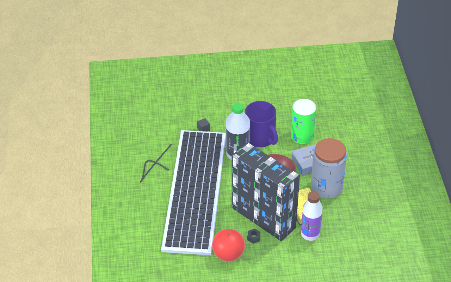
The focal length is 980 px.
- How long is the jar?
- 0.17 m
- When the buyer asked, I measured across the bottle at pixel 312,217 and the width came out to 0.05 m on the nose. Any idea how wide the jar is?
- 0.09 m
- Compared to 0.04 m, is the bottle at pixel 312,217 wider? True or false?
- true
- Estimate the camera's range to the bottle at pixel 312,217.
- 2.54 m
